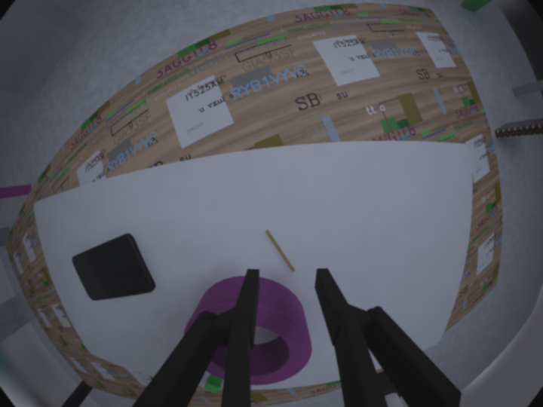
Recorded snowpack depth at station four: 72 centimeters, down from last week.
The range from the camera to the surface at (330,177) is 17.1 centimeters.
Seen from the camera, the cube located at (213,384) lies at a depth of 19.1 centimeters.
